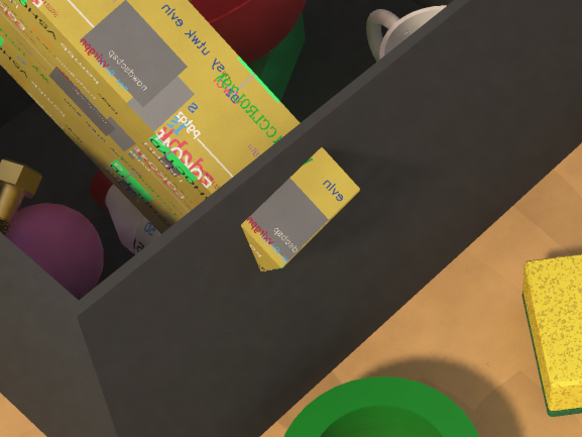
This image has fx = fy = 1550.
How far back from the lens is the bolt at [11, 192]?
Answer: 91.4 centimetres
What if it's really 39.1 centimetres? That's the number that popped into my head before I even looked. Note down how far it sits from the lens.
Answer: 91.4 centimetres
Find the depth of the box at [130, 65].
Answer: 74.1 centimetres
